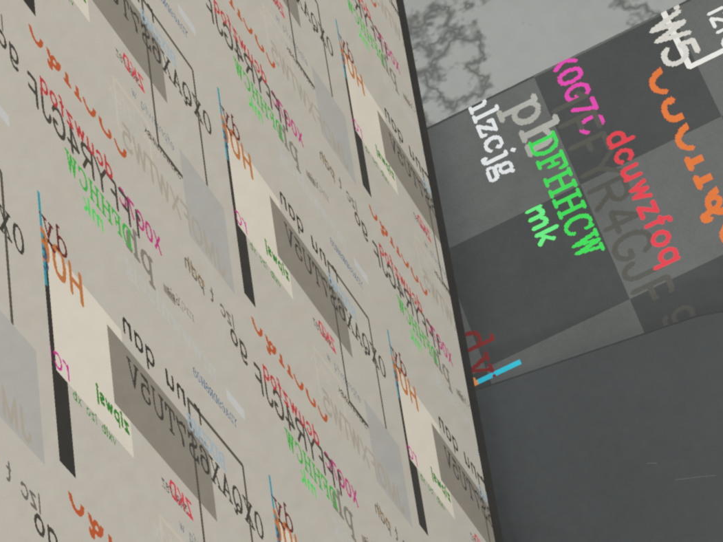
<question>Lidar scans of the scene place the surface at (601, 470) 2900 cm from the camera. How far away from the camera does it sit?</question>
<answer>About 92.1 cm, going by the photo. Is 2900 cm a typo?</answer>
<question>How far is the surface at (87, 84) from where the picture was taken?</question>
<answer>About 61.4 cm</answer>
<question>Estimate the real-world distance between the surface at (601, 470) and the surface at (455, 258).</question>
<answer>About 10.7 cm</answer>
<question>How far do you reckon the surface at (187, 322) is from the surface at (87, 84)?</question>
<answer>About 5.2 cm</answer>
